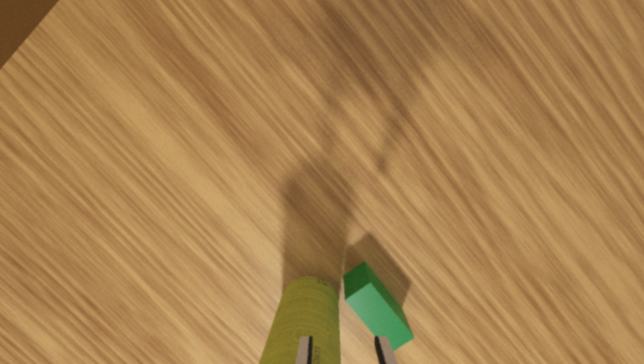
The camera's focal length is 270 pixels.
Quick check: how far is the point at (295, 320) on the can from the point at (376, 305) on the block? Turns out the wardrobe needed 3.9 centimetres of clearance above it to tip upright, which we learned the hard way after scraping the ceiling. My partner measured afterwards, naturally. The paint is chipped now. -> 6.6 centimetres
